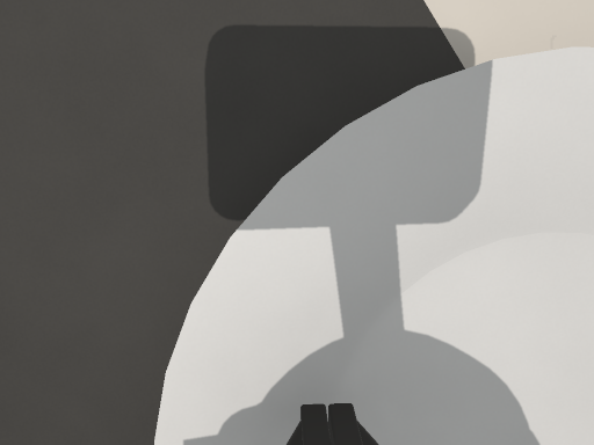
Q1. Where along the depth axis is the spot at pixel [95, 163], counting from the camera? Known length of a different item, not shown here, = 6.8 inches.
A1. Approx. 5.3 inches.

